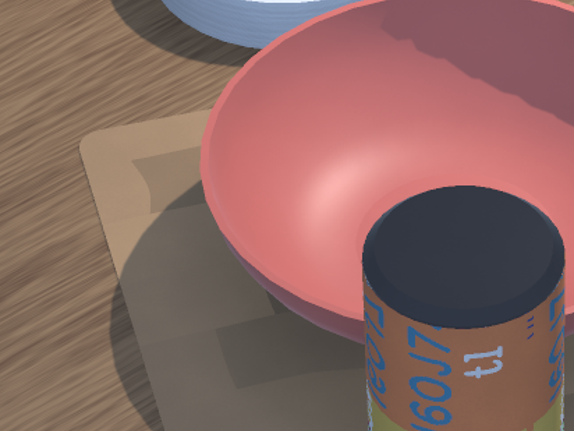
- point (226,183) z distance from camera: 5ft
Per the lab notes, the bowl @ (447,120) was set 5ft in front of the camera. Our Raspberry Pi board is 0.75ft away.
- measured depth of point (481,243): 4ft
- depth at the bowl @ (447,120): 5ft
